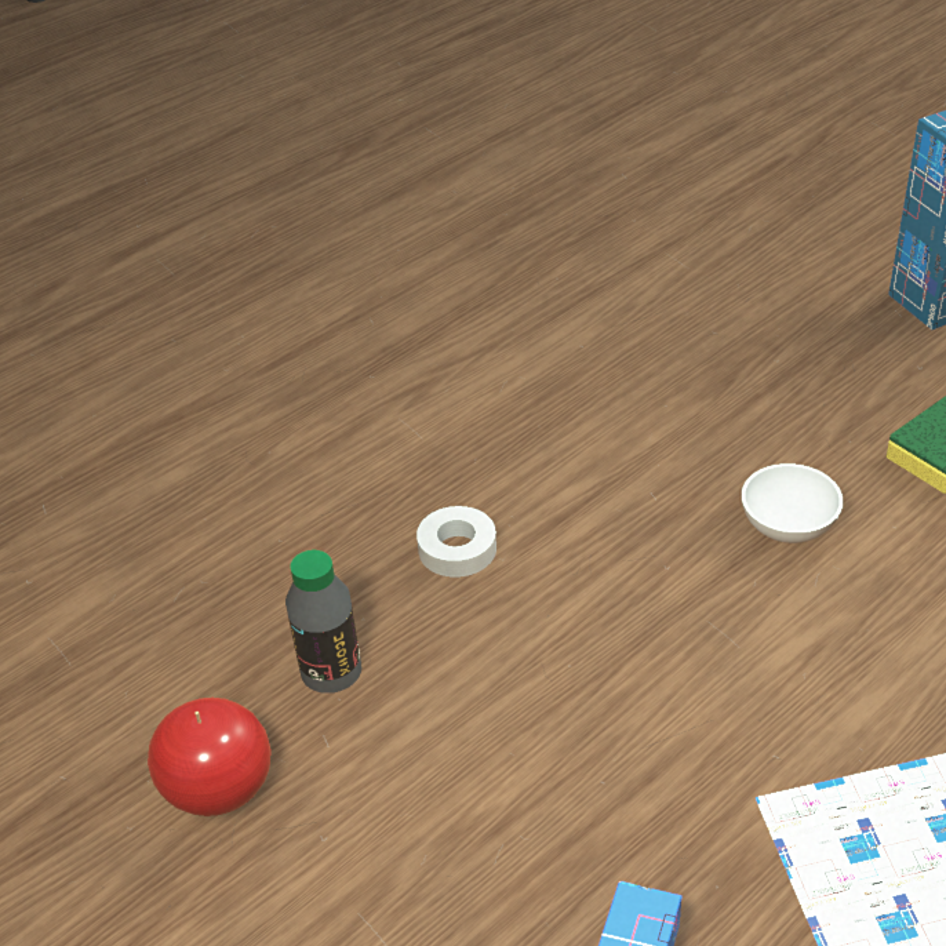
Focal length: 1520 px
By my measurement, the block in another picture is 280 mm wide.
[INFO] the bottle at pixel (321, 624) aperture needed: 45 mm
